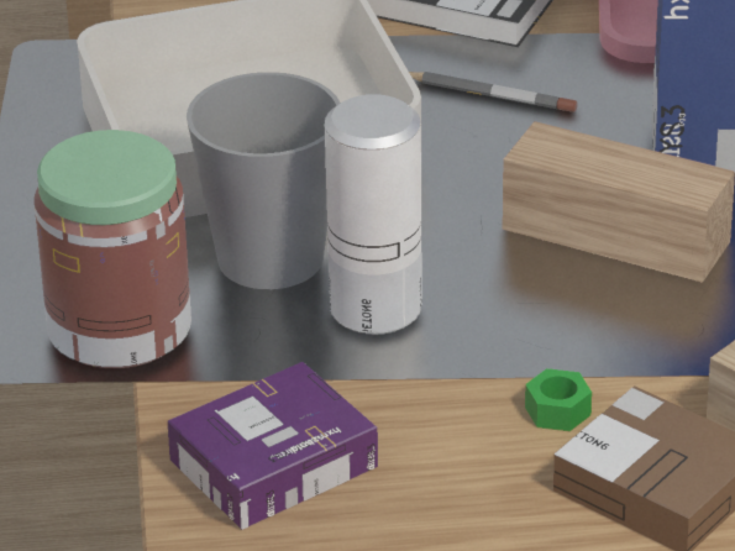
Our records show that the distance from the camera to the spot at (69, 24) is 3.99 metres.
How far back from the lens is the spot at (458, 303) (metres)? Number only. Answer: 2.03
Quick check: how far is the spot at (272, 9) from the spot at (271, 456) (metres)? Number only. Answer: 0.54
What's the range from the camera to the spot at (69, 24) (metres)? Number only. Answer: 3.99
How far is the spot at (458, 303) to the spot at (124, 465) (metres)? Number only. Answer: 1.58
